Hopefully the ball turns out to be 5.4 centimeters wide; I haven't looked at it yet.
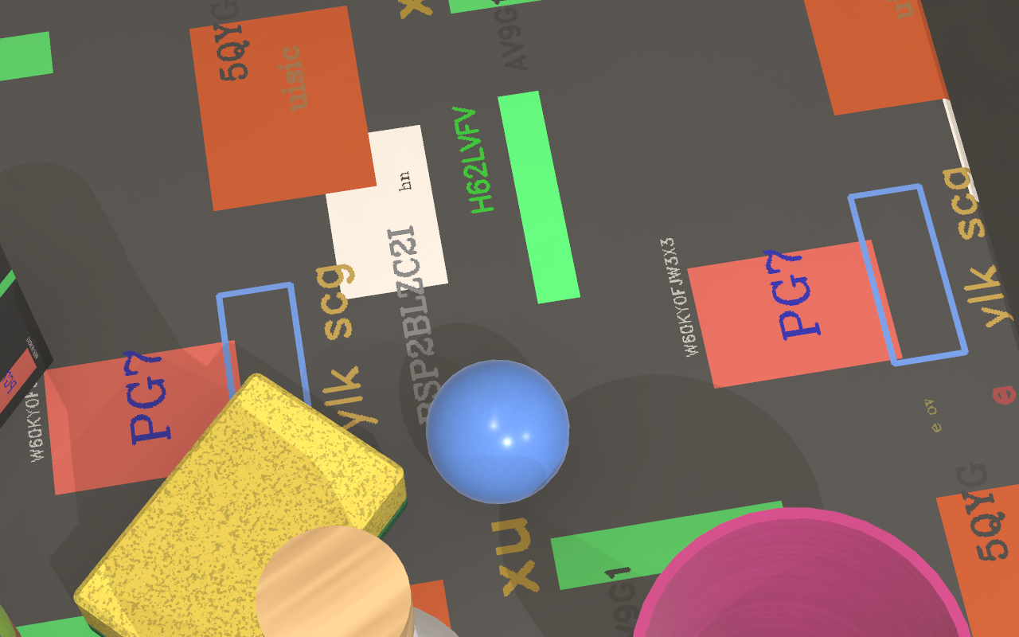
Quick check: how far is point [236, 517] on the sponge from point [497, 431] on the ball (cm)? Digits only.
8
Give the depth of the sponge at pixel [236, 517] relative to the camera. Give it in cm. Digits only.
66.5
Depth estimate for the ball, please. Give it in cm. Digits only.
66.2
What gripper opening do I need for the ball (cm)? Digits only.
4.2
